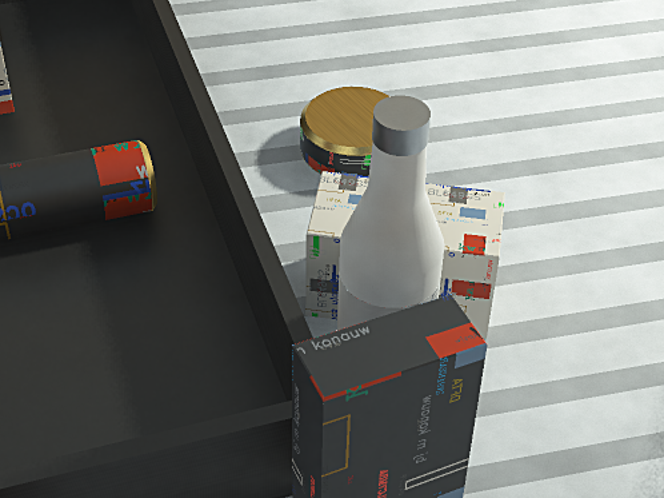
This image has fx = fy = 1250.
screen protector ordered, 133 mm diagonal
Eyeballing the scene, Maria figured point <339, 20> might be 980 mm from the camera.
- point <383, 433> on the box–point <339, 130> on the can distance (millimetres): 369
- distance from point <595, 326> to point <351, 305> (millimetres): 220
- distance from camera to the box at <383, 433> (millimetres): 643
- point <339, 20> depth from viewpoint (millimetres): 1132
